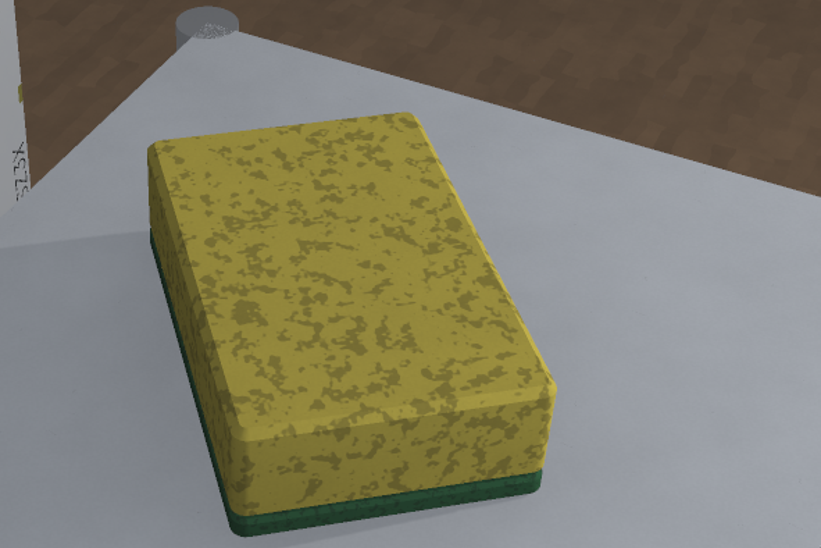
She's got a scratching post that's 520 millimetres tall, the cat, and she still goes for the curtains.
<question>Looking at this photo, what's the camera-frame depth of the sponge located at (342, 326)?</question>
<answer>388 millimetres</answer>
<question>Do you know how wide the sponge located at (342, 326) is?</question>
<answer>81 millimetres</answer>
